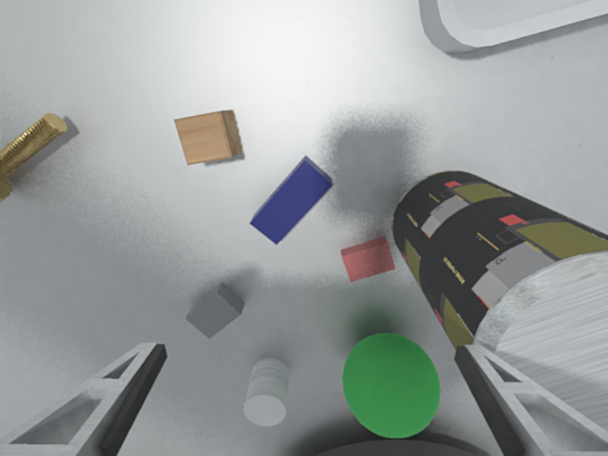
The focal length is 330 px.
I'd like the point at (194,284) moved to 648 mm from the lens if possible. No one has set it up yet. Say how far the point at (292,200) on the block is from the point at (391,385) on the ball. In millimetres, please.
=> 121
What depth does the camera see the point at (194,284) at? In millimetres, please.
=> 233
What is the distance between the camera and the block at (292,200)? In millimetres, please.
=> 190
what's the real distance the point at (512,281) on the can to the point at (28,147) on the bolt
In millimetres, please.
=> 240
